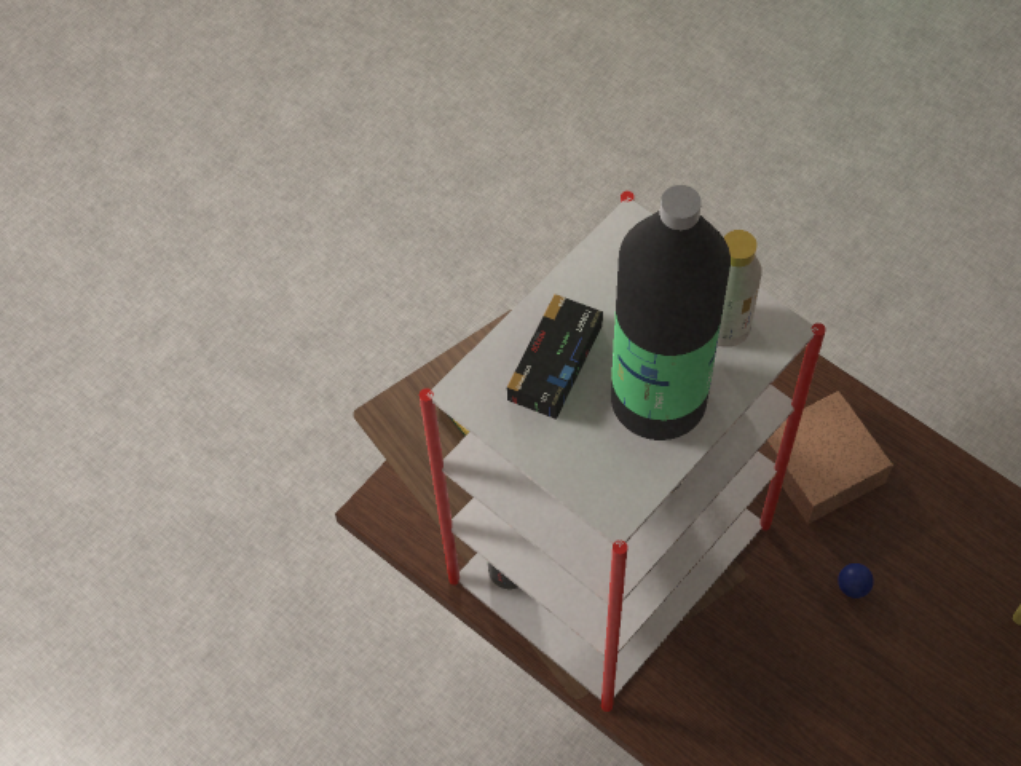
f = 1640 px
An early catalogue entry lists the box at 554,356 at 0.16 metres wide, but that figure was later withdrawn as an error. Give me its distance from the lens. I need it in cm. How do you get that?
Actual size ≈ 5.1 cm
Edge pixels: (530, 343), (580, 368)
Size in the image = sqrt((580 - 530)^2 + (368 - 343)^2) = 56 px
Distance = focal length * actual size / size in the image = 1640 * 5.1 / 56 = 149.4 cm
